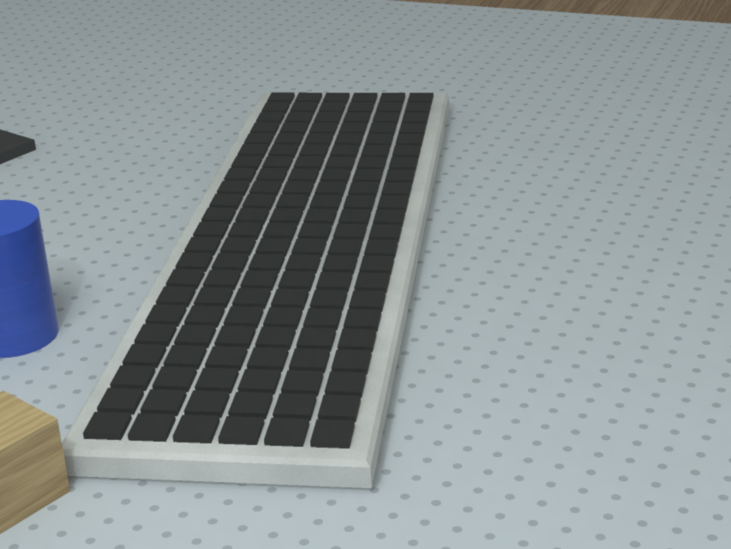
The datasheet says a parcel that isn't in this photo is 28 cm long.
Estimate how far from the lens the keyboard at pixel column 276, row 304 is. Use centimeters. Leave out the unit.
64.7
